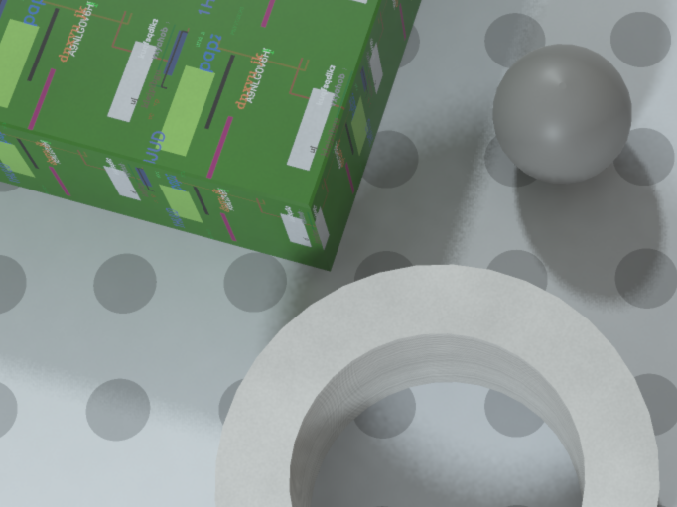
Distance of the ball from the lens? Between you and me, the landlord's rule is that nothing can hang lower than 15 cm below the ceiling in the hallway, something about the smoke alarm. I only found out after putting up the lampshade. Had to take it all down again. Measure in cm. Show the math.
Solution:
True span: about 3.9 cm
Opposite edges: (493, 113), (631, 113)
Span in pixels = 631 - 493 = 138 px
Focal length: about 2110 px
Depth = focal length * true span / span in pixels = 2110 * 3.9 / 138 = 59.6 cm
